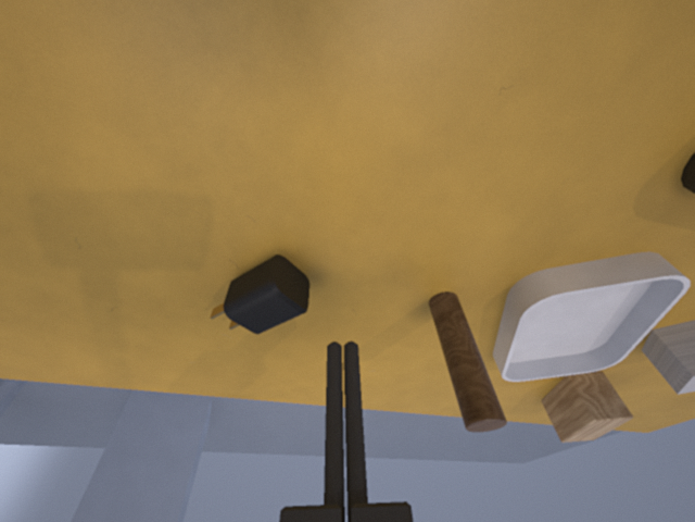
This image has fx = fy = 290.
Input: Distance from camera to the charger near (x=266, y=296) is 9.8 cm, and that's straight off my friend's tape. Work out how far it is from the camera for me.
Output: 9.8 cm
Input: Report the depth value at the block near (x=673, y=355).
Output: 15.1 cm
